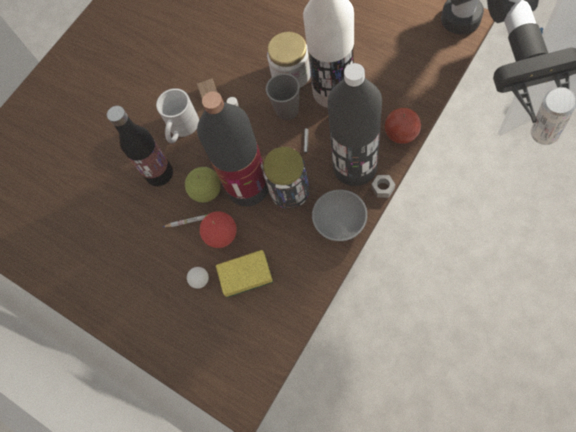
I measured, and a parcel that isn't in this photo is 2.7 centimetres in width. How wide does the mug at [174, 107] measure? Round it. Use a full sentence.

The mug at [174, 107] has a width of 6 centimetres.

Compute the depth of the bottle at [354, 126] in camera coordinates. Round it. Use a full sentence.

In camera coordinates, the bottle at [354, 126] has a depth of 91 centimetres.

